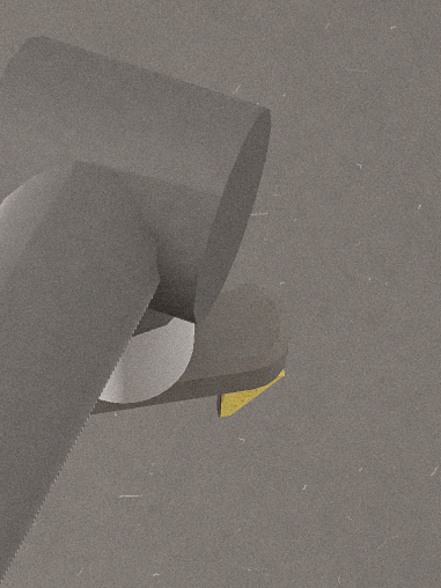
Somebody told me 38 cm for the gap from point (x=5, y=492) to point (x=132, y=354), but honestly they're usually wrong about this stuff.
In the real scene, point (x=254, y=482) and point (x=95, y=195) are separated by 54.3 cm, point to point.
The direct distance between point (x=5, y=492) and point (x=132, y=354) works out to 19 cm.
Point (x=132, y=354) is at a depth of 81.1 cm.
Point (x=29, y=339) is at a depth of 65.2 cm.
